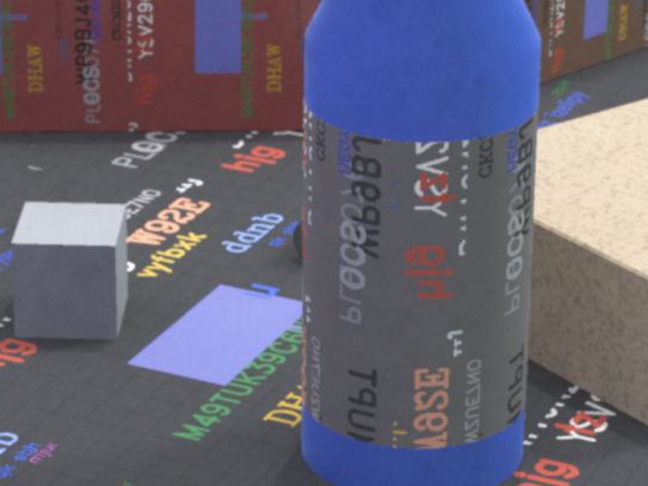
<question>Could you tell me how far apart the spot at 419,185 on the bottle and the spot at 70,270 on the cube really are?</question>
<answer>about 143 mm</answer>
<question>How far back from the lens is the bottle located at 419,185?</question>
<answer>about 648 mm</answer>
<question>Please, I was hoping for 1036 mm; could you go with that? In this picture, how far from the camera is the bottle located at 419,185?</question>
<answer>about 648 mm</answer>
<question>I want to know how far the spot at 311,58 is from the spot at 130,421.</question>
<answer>about 121 mm</answer>
